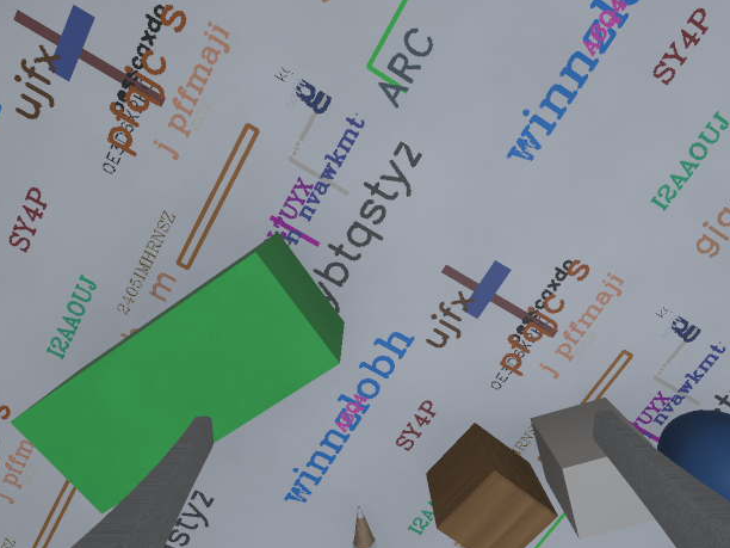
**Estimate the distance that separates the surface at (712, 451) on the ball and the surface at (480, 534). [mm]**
92 millimeters

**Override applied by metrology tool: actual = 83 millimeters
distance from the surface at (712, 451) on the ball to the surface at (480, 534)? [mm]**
83 millimeters

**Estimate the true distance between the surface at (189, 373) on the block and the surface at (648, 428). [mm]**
175 millimeters

